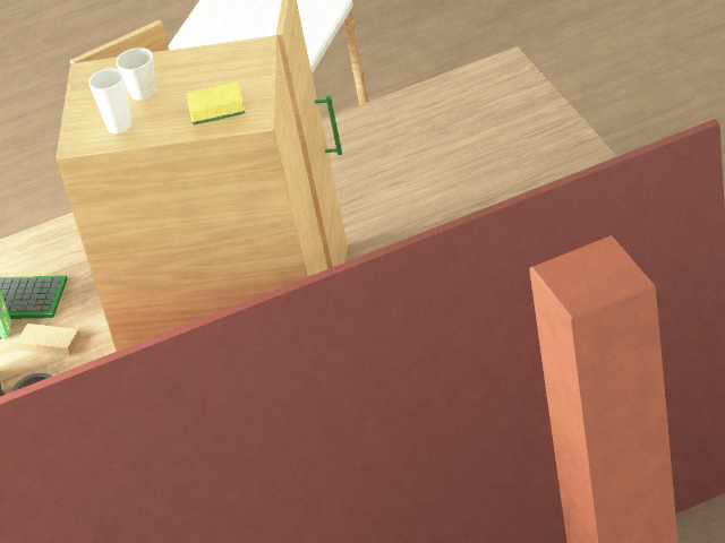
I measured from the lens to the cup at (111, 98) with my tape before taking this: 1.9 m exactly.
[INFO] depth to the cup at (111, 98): 1.9 m.
